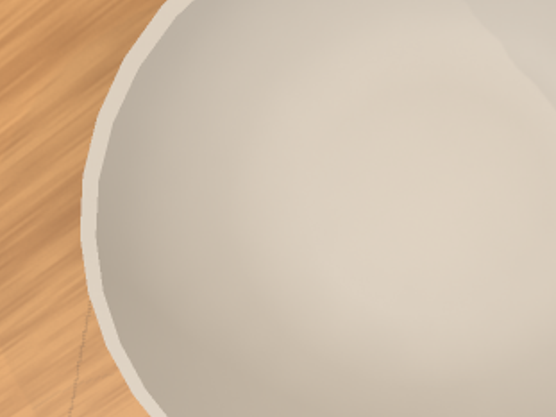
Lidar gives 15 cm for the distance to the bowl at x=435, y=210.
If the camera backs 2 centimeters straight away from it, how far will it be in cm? 17 centimeters
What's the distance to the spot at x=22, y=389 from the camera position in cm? roughly 17.5 centimeters
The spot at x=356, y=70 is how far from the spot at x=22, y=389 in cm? roughly 9.2 centimeters
